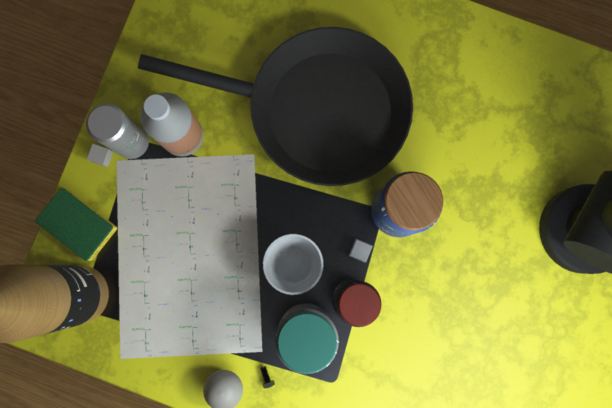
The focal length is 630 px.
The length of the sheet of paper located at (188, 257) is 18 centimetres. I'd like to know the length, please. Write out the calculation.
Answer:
Physical span ≈ 18.0 cm (your figure)
Answer: 18.0 cm
